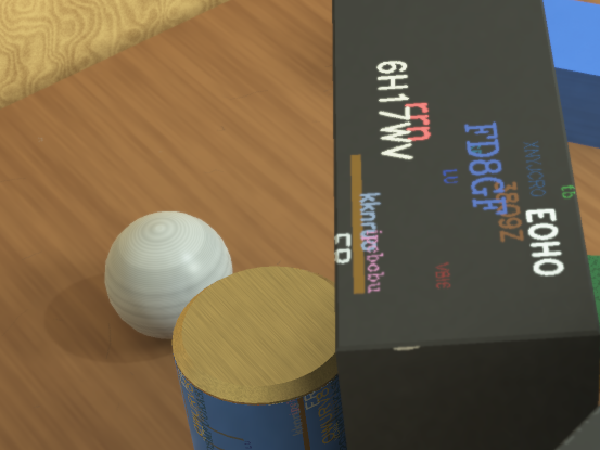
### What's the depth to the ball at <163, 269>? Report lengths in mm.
About 696 mm.

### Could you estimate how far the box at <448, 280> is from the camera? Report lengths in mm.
The camera is 360 mm from the box at <448, 280>.

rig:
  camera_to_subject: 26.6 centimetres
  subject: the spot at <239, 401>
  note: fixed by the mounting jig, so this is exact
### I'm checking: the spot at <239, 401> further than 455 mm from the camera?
No.

